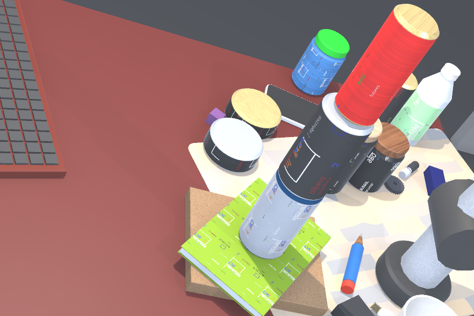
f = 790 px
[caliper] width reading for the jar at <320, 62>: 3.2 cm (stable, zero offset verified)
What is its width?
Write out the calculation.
True span = 3.2 cm (as stated)
No estimate is needed, so the answer is 3.2 cm.
